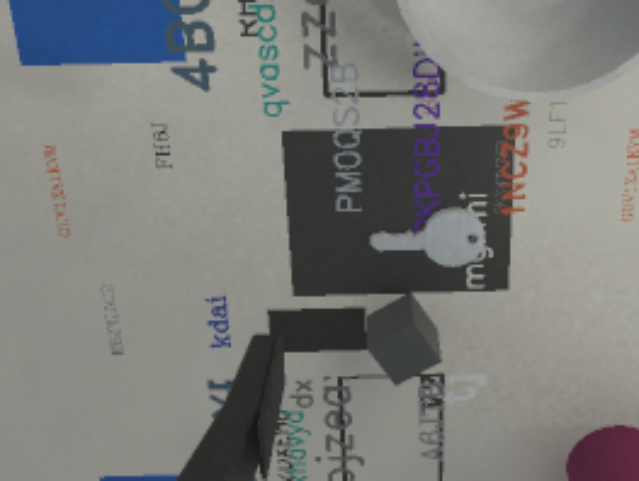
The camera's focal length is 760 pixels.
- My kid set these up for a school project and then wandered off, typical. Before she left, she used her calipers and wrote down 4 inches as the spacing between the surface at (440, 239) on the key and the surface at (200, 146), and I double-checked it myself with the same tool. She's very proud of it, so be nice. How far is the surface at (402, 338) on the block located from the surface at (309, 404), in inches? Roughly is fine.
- Straight line: 3 inches.
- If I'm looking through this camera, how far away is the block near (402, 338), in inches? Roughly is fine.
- That's 12 inches.
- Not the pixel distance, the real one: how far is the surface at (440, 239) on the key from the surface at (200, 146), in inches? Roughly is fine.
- That's given as 4 inches.
